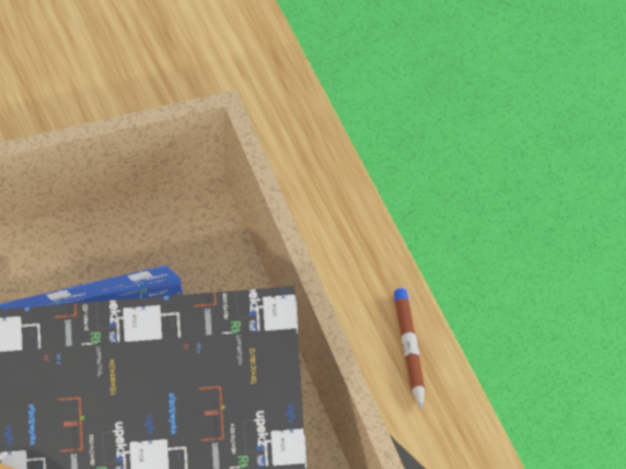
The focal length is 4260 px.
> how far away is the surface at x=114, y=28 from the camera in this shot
3.14 m
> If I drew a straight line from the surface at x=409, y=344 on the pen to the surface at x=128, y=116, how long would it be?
0.26 m
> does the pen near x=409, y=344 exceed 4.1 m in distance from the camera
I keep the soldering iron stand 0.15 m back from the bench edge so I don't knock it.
no
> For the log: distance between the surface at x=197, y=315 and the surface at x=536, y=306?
1.41 m
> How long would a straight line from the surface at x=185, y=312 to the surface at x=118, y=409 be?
0.08 m
